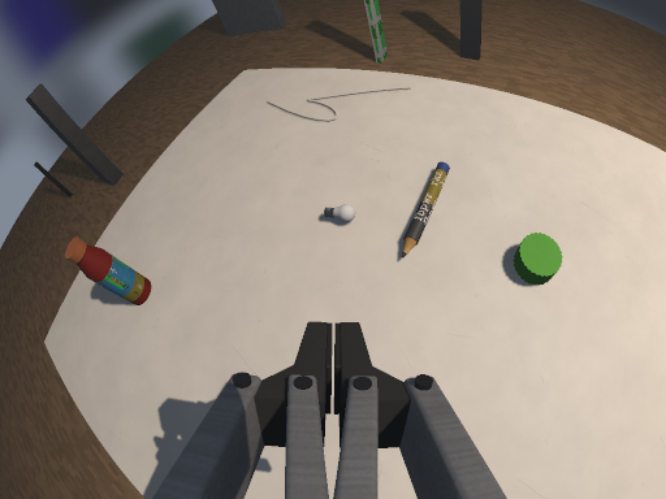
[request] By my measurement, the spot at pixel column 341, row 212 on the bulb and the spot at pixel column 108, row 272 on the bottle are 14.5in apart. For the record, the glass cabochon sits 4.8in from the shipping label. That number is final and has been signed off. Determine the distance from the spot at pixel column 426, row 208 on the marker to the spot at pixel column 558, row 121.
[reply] 14.4in.
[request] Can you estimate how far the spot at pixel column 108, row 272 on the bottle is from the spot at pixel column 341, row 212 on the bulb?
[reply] 14.5in.
